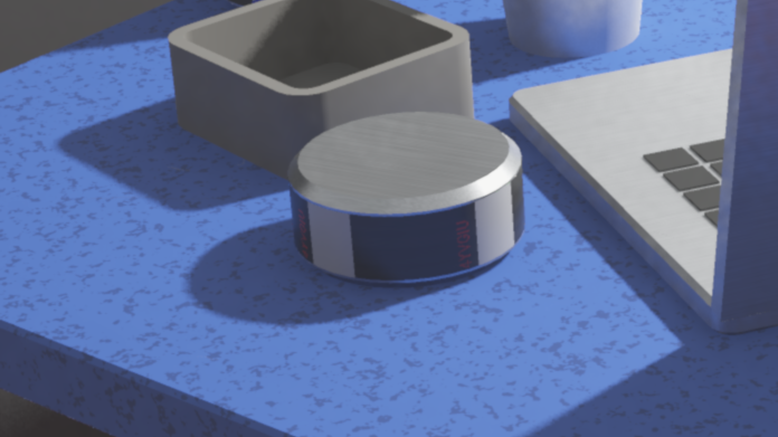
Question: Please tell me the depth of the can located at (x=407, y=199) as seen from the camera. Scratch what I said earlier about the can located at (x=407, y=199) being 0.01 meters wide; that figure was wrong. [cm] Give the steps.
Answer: True size ≈ 8.3 cm
Opposite edges: (291, 209), (522, 190)
Apparent size = √((522 - 291)² + (209 - 190)²) = 232 px
Focal length ≈ 2690 px
Depth = focal length × true size / apparent size = 2690 × 8.3 / 232 = 96.2 cm
